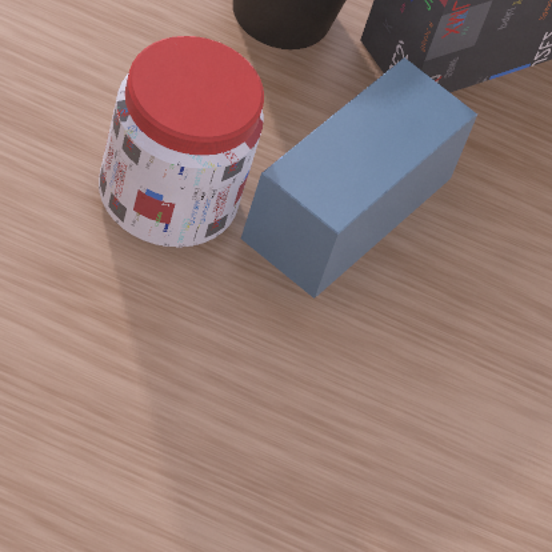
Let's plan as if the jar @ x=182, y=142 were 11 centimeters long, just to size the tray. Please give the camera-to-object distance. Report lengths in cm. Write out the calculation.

Actual size: about 11.3 cm
Edge pixels: (150, 241), (211, 40)
Size in pixels = sqrt((211 - 150)^2 + (241 - 40)^2) = 210 px
Focal length: about 2310 px
Distance = focal length * actual size / size in pixels = 2310 * 11.3 / 210 = 124.3 cm
